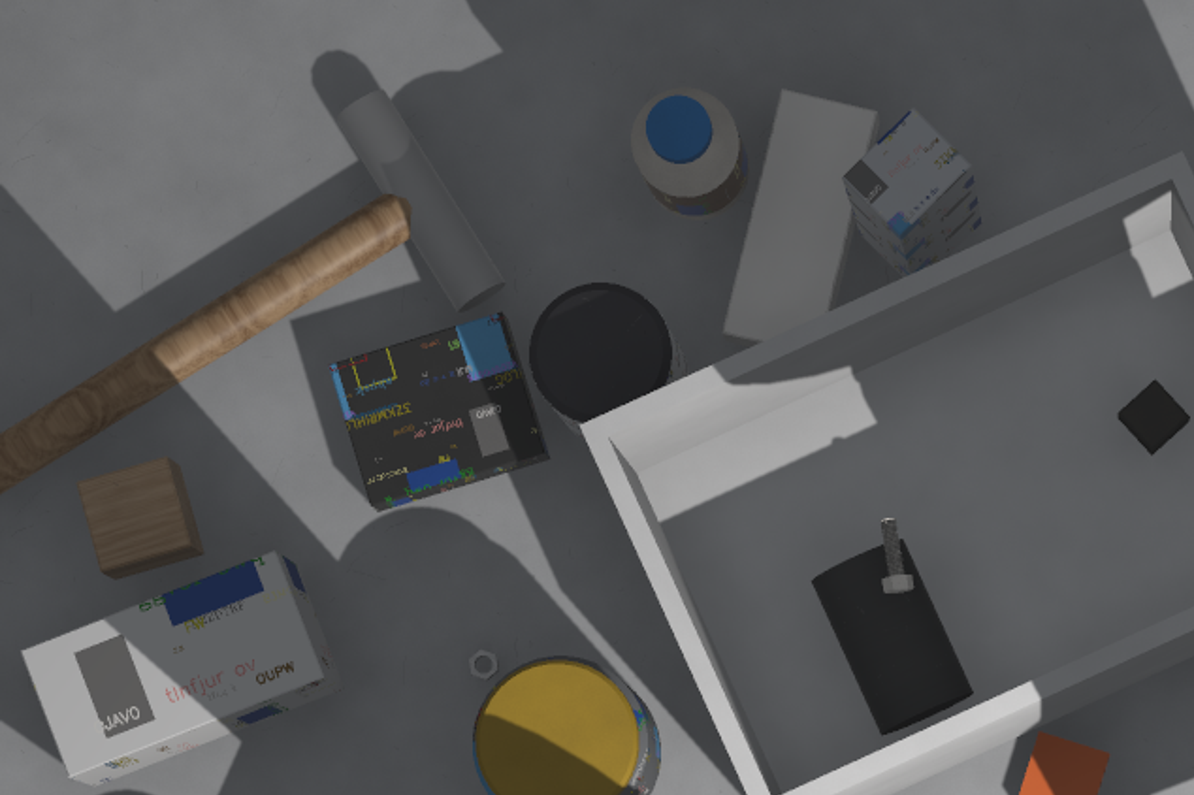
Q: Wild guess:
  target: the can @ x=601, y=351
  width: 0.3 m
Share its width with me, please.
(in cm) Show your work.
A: Depth ≈ 295.9 cm
Edge pixels: (539, 390), (659, 312)
Span in pixels = √((659 − 539)² + (390 − 312)²) = 143 px
Focal length ≈ 6430 px
Physical span = depth × span in pixels ÷ focal length = 295.9 × 143 ÷ 6430 = 6.6 cm
